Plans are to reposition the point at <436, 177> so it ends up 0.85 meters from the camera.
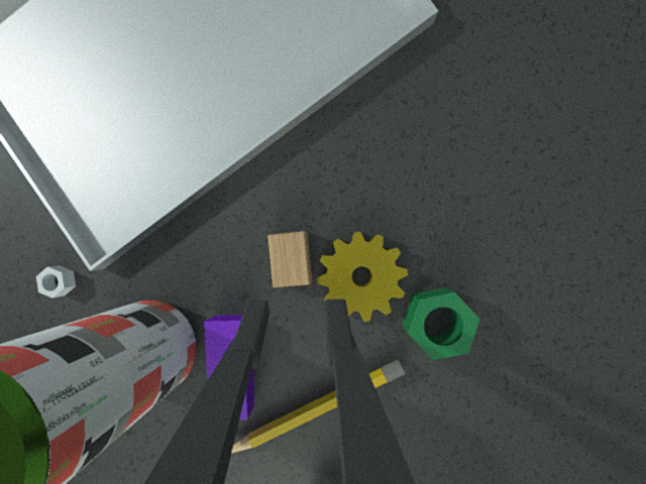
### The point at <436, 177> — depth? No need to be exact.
It's about 0.22 meters away.

